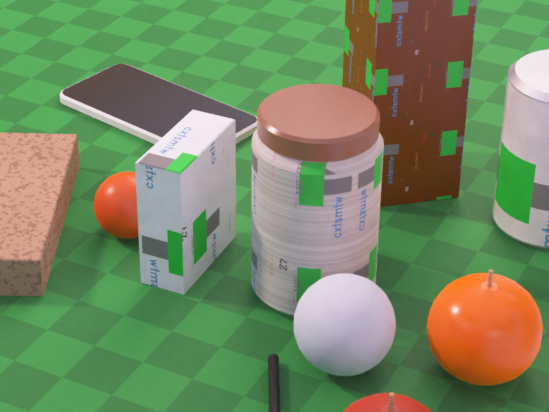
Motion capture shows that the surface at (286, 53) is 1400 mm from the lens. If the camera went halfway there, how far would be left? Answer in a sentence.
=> It works out to 700 mm.
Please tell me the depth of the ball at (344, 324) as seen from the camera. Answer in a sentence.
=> The camera is 929 mm from the ball at (344, 324).
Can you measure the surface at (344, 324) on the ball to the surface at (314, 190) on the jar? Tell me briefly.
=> 96 mm
